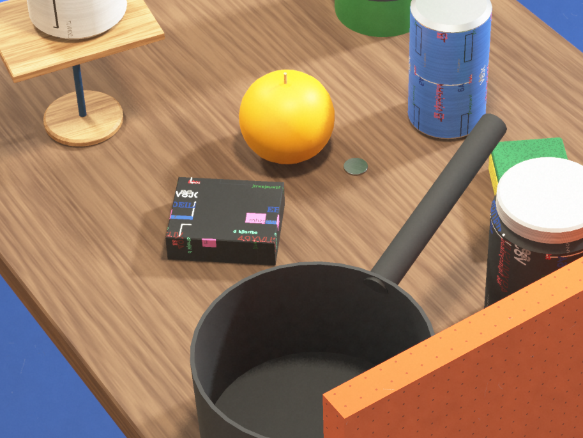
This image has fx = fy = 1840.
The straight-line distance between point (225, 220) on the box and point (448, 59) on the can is 22 centimeters.
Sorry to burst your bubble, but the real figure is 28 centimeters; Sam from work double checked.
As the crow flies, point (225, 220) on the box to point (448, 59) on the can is 28 centimeters.
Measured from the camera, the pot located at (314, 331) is 171 centimeters away.
